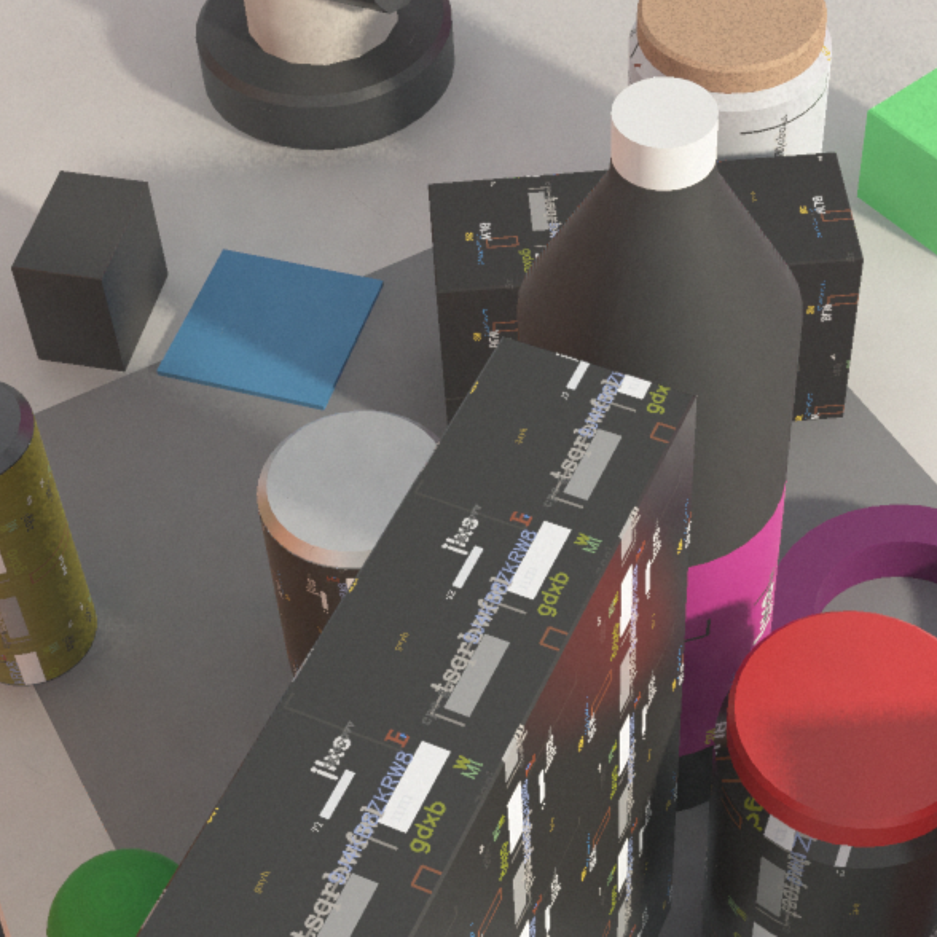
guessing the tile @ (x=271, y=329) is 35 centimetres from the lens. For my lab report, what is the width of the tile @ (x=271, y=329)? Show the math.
Depth ≈ 97.8 cm
Opposite edges: (190, 311), (352, 345)
Span in the image = sqrt((352 - 190)^2 + (345 - 311)^2) = 166 px
Focal length ≈ 2140 px
Physical span = depth * span in the image / focal length = 97.8 * 166 / 2140 = 7.6 cm
